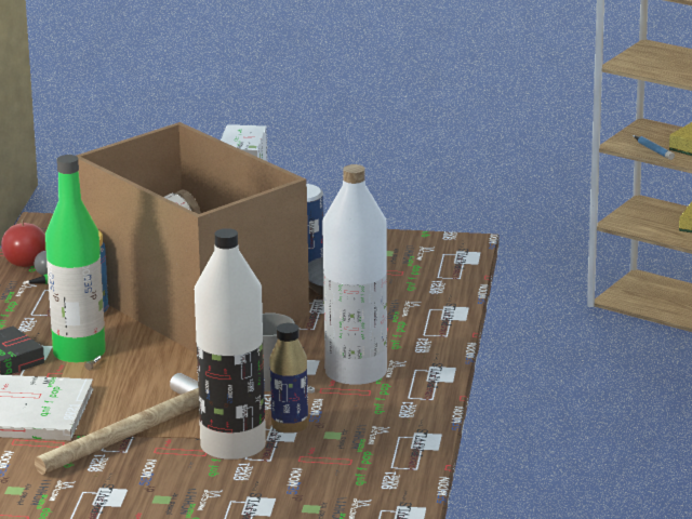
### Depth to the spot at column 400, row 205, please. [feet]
The spot at column 400, row 205 has a depth from the camera of 20.7ft.

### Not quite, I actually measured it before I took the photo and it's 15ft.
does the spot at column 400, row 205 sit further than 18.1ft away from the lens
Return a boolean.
False

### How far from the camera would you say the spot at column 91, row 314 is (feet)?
The camera is separated from the spot at column 91, row 314 by 8.7ft.

